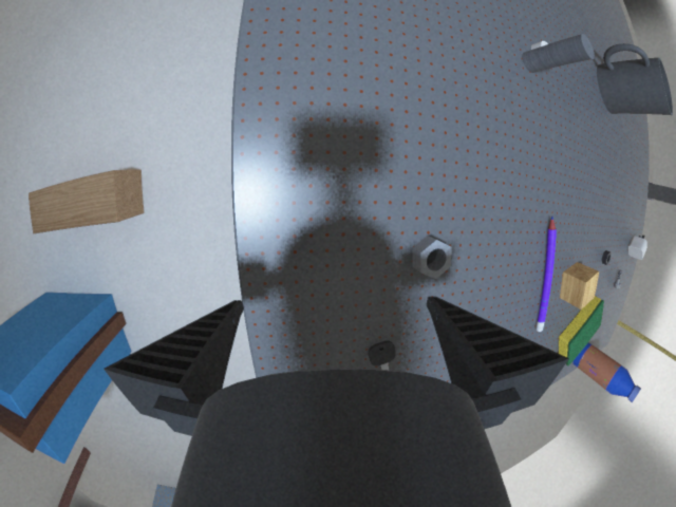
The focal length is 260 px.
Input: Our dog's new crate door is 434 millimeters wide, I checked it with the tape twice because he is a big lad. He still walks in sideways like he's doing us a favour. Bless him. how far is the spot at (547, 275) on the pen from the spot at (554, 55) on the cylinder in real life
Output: 219 millimeters
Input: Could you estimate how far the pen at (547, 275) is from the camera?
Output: 222 millimeters
